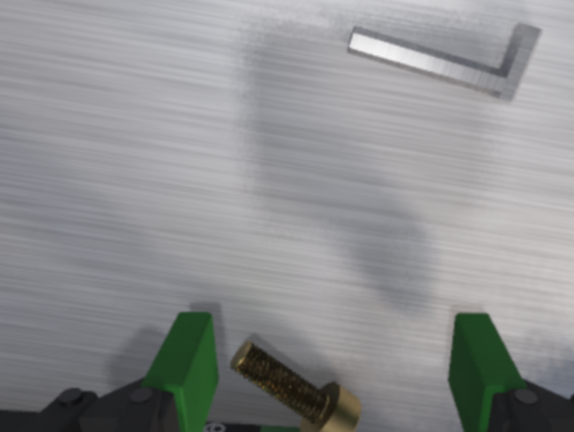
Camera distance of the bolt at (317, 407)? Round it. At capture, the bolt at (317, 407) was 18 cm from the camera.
18 cm.
